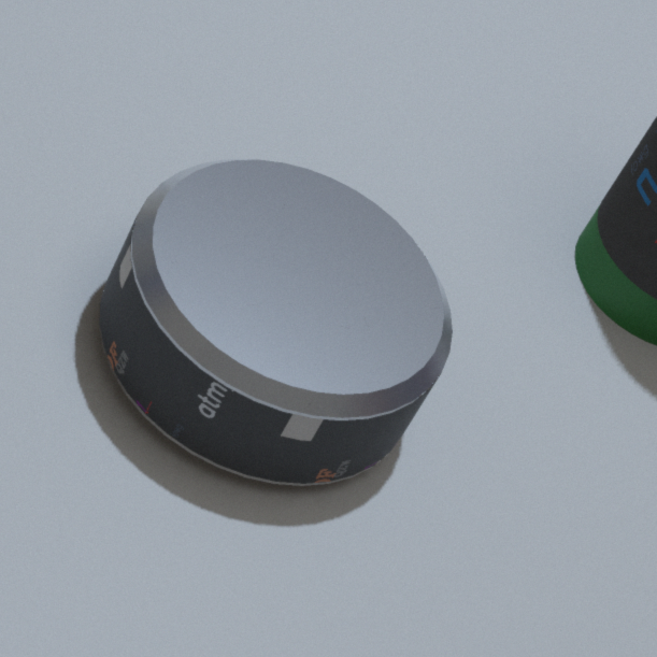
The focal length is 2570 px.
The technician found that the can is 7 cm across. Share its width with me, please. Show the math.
Actual span = 7.0 cm, as given
There's nothing to calculate: the width is 7.0 cm.
